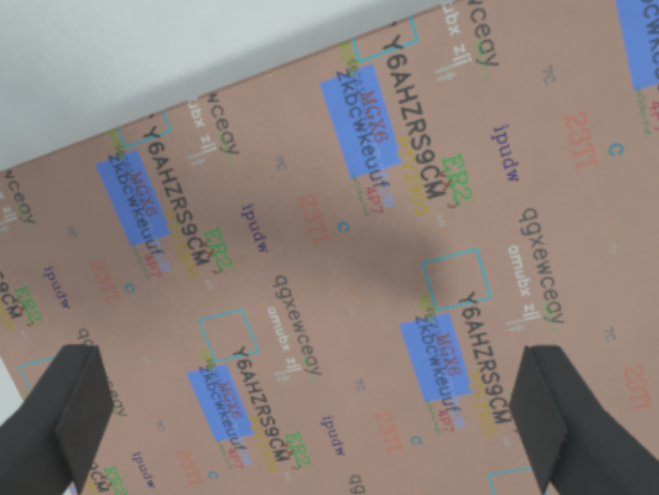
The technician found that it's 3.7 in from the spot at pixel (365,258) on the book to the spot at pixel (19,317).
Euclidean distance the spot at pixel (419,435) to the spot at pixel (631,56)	3.7 in.
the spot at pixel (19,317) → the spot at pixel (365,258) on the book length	3.7 in.
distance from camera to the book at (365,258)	5 in.
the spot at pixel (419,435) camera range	5.5 in.
